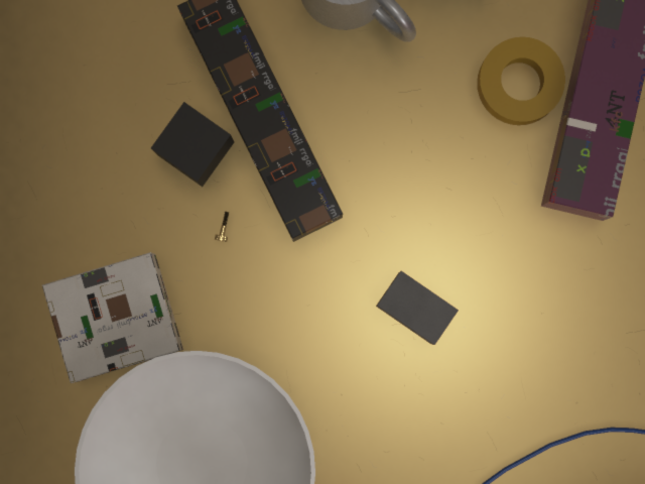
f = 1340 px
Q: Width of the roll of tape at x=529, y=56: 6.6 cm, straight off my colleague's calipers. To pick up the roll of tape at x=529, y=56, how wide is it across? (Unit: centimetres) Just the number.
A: 6.6
